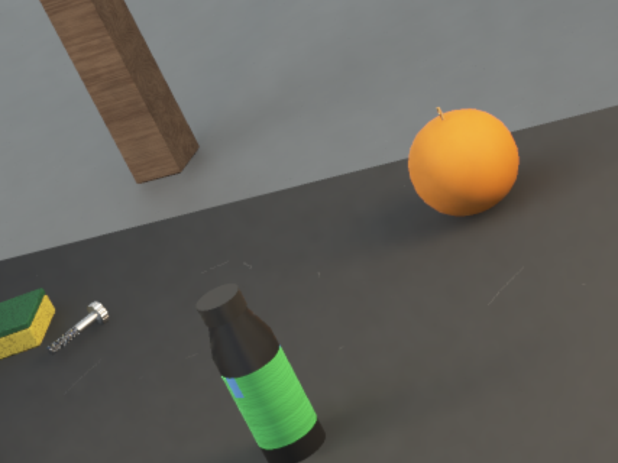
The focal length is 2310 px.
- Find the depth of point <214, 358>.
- It's 1.48 m away.
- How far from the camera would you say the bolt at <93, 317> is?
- I'd estimate 1.83 m.
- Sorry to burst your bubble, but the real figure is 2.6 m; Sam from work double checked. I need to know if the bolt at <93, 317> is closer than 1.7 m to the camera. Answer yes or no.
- No.
